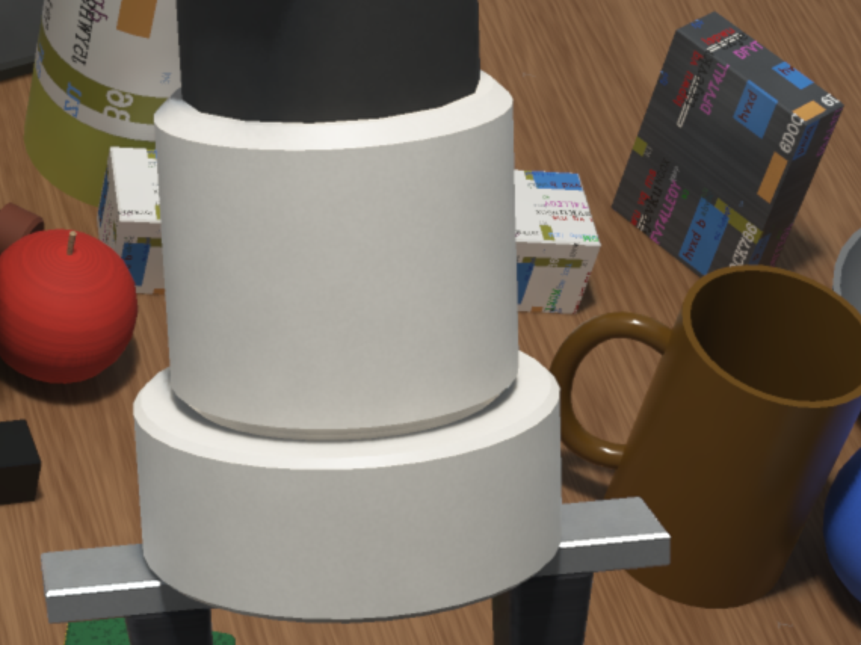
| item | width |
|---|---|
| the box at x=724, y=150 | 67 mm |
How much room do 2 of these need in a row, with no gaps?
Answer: 134 mm
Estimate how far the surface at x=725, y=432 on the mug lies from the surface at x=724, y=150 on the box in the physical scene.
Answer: 175 mm
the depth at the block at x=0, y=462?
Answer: 884 mm
